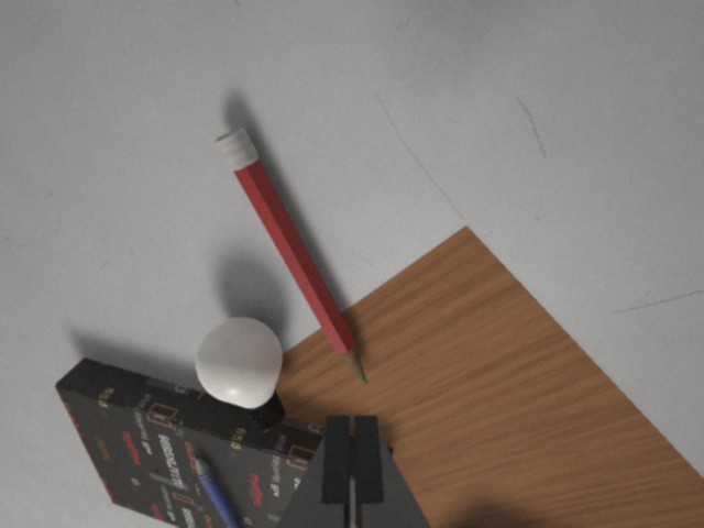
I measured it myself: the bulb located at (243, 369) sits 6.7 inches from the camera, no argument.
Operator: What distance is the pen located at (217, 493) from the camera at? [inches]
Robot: 9.6
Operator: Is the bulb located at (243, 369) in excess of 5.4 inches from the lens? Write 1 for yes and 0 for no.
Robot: 1
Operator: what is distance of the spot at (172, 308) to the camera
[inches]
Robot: 8.3
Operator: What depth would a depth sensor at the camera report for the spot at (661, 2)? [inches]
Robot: 4
